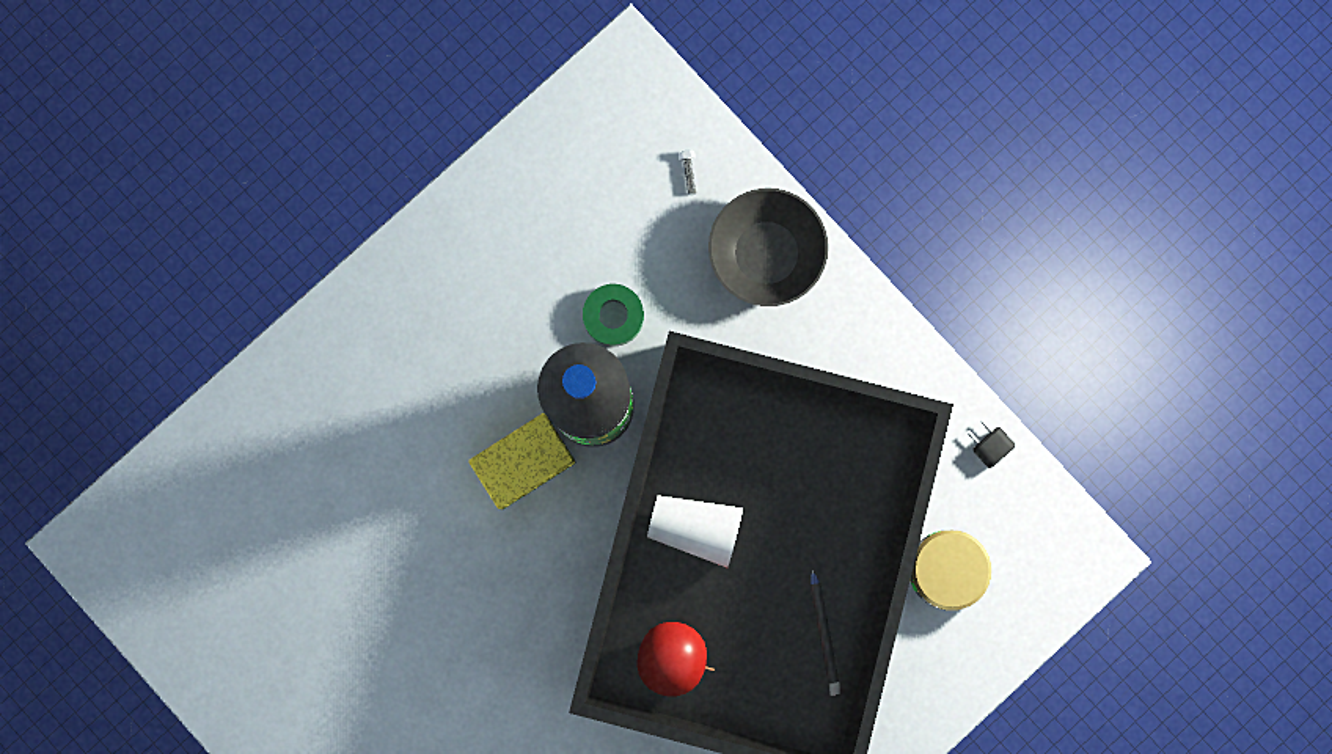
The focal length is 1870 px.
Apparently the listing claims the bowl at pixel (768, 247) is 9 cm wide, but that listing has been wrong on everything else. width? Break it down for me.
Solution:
Distance: about 201.8 cm
Endpoints: (709, 247), (827, 247)
Size in the image = 827 - 709 = 118 px
Actual size = distance * size in the image / focal length = 201.8 * 118 / 1870 = 12.7 cm
